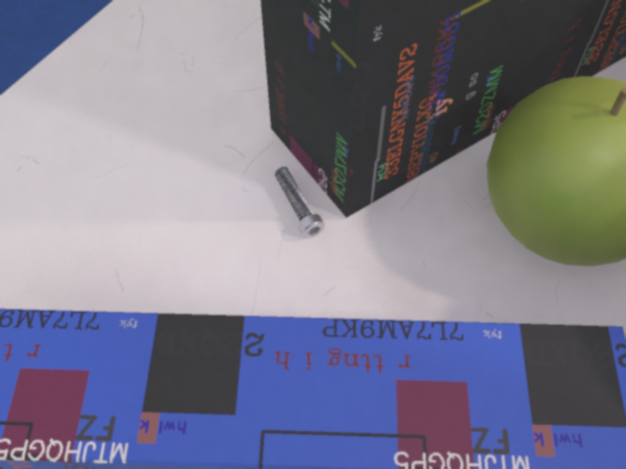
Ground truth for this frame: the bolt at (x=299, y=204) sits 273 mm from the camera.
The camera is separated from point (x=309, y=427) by 196 mm.
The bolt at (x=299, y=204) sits 273 mm from the camera.
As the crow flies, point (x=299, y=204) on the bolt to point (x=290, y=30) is 66 mm.
